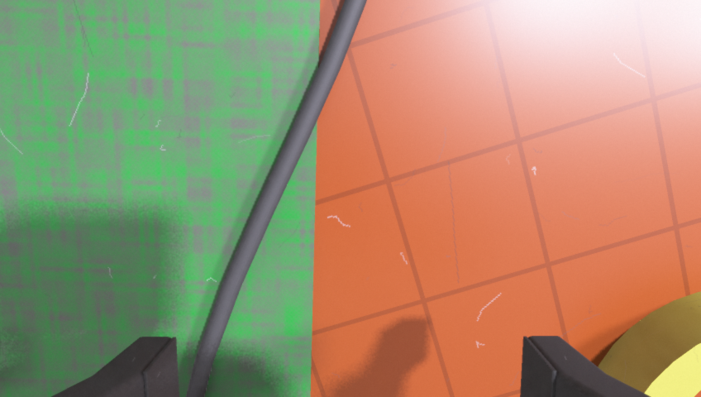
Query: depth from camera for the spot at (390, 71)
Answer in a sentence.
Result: The range from the camera to the spot at (390, 71) is 16 cm.
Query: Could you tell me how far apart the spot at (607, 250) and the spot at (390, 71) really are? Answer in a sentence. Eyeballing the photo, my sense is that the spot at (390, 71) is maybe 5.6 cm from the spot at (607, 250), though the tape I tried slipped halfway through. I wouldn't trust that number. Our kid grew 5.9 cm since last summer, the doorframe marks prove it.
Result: The vector from the spot at (607, 250) to the spot at (390, 71) has a length of 10.1 cm.
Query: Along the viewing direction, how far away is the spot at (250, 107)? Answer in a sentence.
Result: Relative to the camera, the spot at (250, 107) sits at a depth of 16.1 cm.
